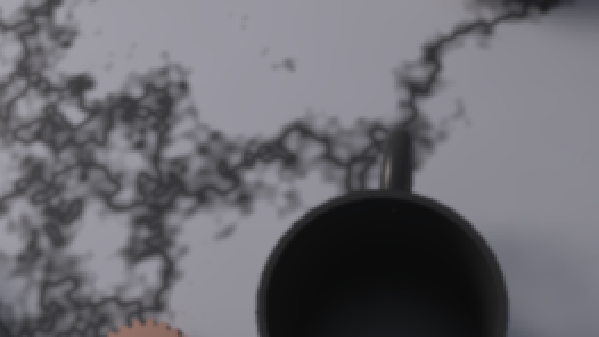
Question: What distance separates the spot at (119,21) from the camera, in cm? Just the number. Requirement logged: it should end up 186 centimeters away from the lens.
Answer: 40.9

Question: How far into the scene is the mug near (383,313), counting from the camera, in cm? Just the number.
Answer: 32.9

